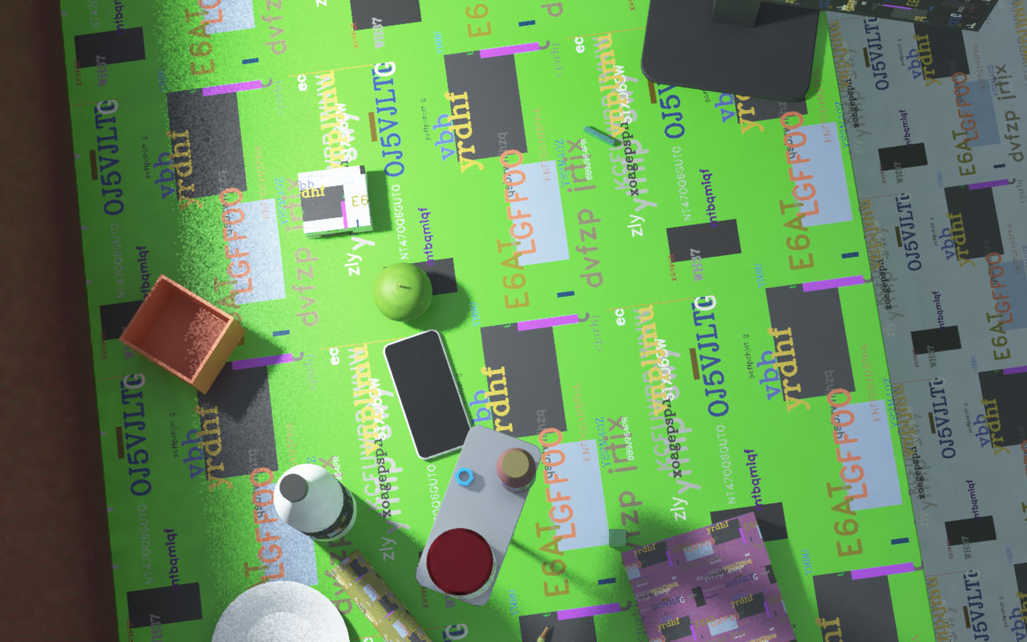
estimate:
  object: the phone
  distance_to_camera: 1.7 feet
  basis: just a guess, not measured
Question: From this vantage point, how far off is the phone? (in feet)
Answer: 7.6

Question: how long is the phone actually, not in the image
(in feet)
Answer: 0.5

